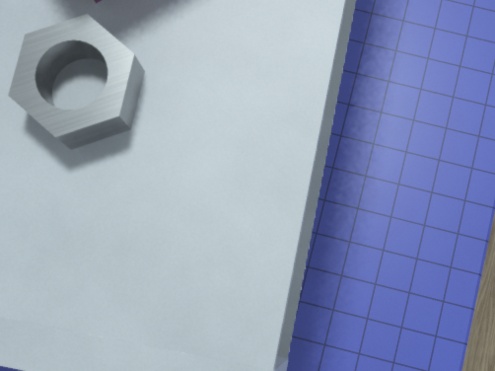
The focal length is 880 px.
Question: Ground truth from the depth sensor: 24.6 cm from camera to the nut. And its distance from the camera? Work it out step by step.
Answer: Depth = 24.6 cm (as stated)
Answer: 24.6 cm
